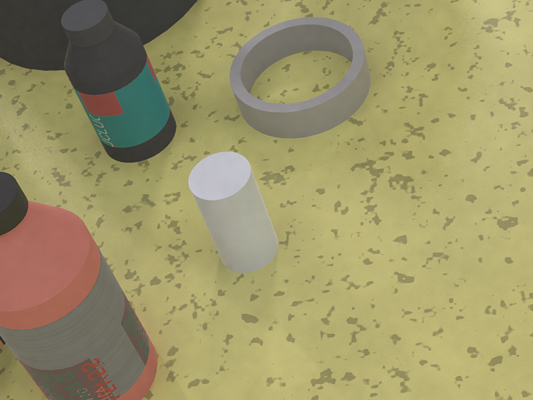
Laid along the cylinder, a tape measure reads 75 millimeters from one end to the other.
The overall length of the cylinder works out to 75 millimeters.
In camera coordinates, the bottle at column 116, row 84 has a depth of 696 millimeters.
